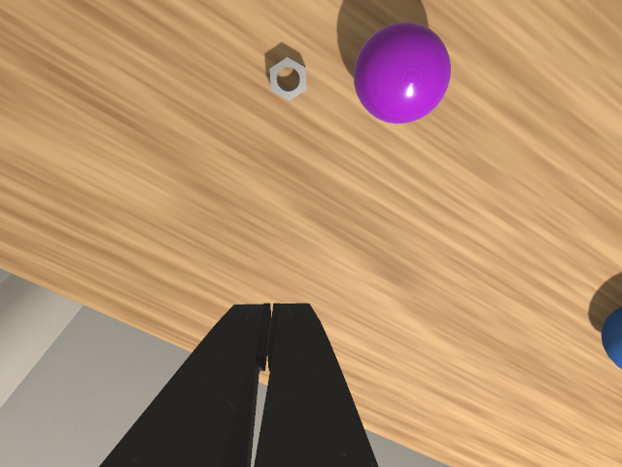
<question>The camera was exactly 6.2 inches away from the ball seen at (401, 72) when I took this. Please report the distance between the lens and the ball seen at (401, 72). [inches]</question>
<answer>6.2 inches.</answer>
